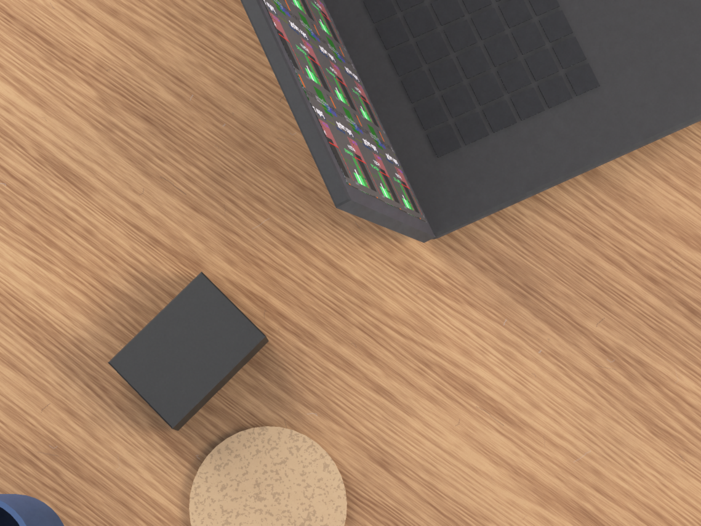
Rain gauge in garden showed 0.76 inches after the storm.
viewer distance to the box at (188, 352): 31.1 inches
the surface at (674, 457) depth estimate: 31.8 inches
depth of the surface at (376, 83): 32.9 inches
